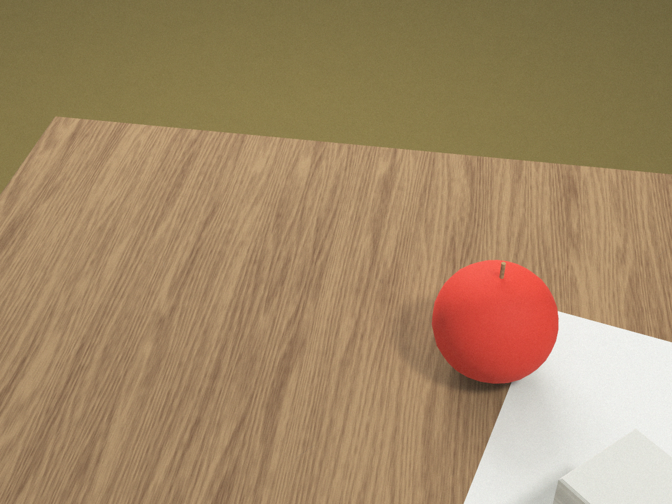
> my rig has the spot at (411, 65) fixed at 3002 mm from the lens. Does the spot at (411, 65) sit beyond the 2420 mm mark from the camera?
yes
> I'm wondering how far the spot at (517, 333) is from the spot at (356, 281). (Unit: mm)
192
